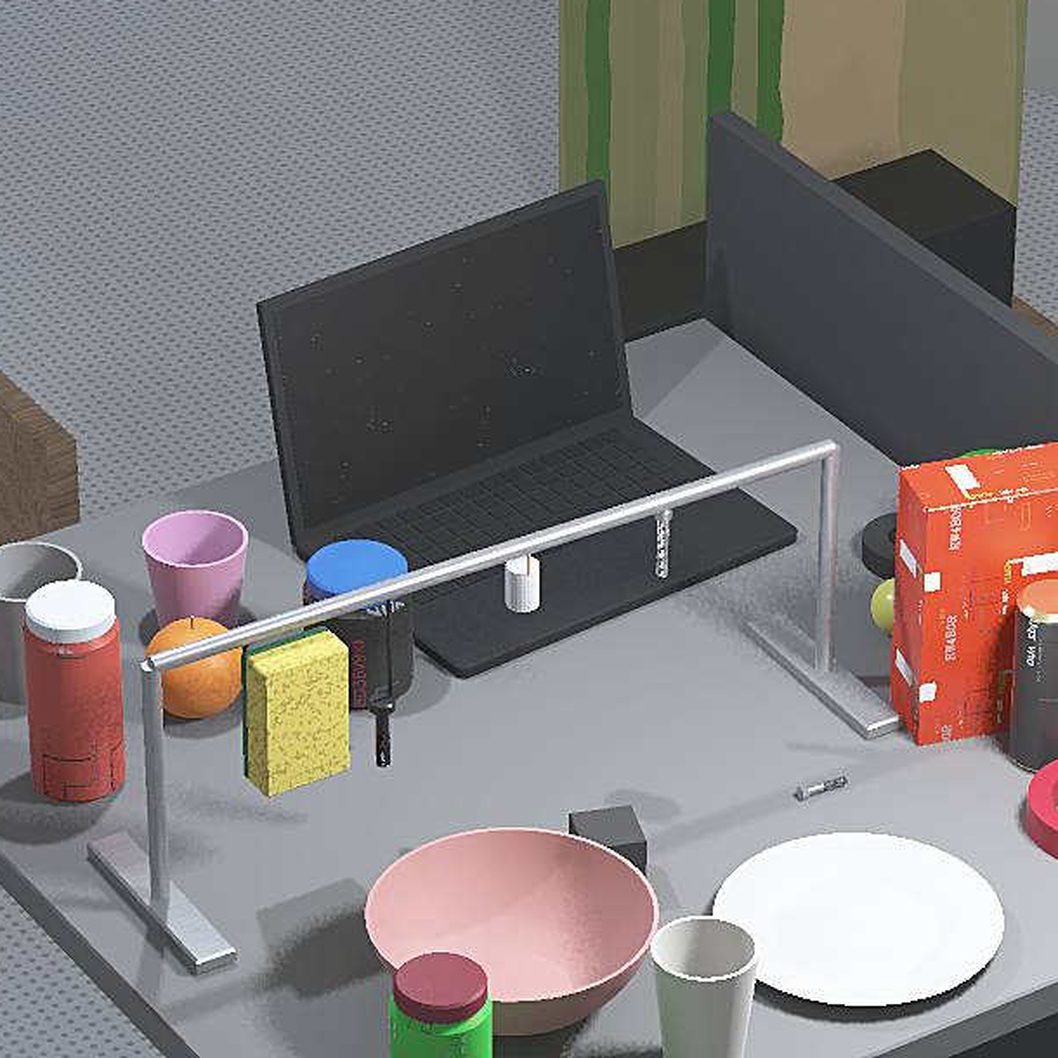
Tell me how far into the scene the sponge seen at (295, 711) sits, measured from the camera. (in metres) 3.83 m.
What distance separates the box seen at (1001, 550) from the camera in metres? 3.99 m.
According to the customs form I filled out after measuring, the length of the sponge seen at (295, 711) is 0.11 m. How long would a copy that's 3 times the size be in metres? 0.33 m.
